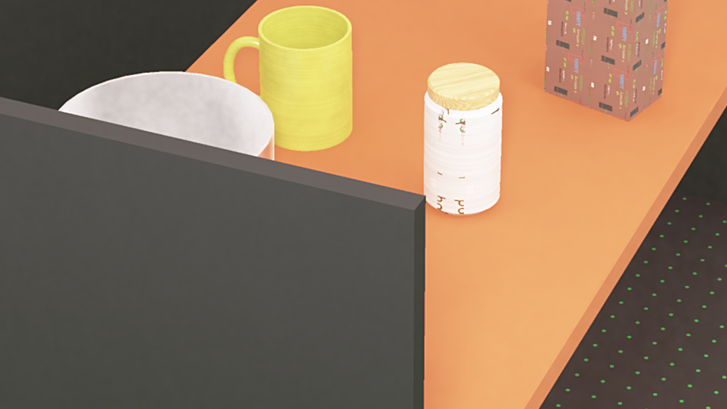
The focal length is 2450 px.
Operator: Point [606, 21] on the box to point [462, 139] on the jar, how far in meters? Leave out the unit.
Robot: 0.24
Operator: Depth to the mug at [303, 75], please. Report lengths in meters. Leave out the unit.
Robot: 2.32
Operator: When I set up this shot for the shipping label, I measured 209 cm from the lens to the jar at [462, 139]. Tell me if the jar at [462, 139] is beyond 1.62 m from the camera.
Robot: Yes.
